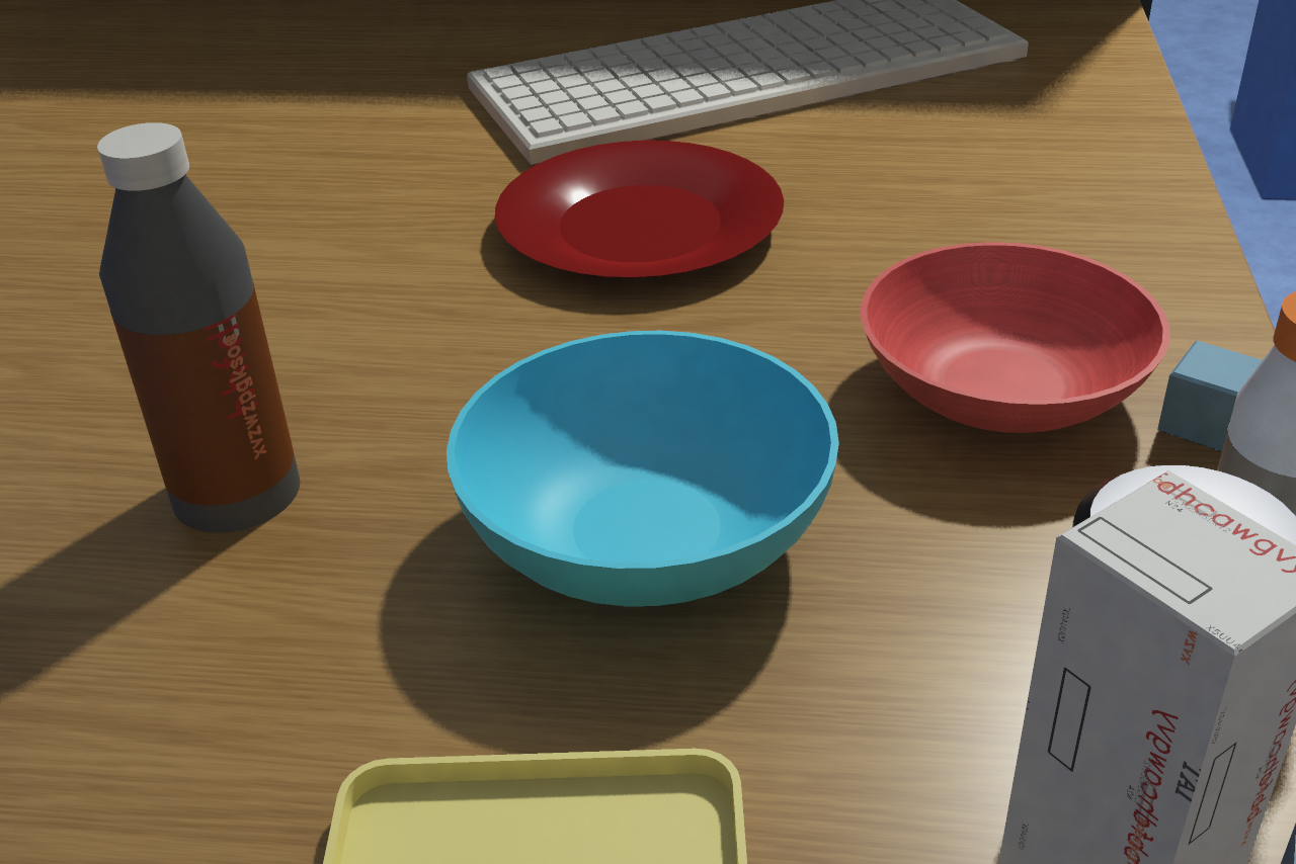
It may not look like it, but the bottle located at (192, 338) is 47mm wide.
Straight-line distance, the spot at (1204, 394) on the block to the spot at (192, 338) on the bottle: 364mm.
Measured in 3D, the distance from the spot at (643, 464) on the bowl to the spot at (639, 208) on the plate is 207mm.
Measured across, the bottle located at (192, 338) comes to 47mm.
